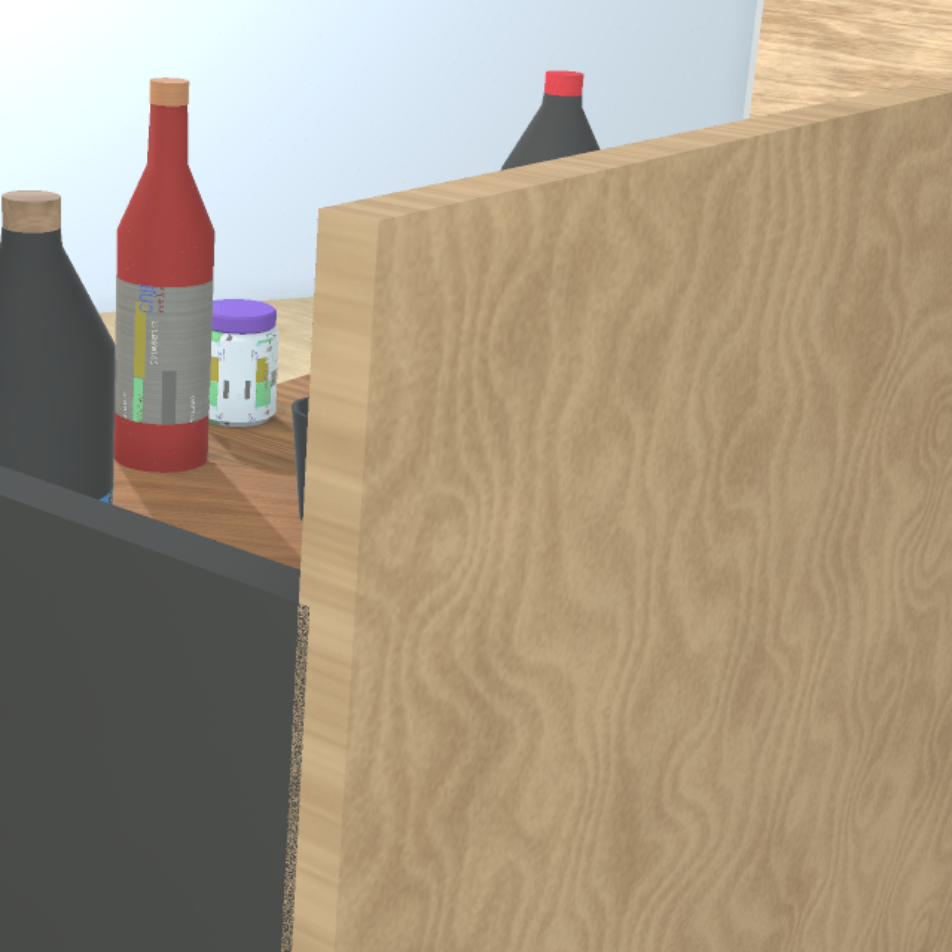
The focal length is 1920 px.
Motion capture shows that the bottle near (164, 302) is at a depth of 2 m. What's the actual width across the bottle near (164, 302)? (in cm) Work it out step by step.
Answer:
Depth ~ 200.0 cm (your figure)
Opposite edges: (116, 274), (213, 275)
Span in the image = sqrt((213 - 116)**2 + (275 - 274)**2) = 97 px
True span = depth * span in the image / focal length = 200.0 * 97 / 1920 = 10.1 cm
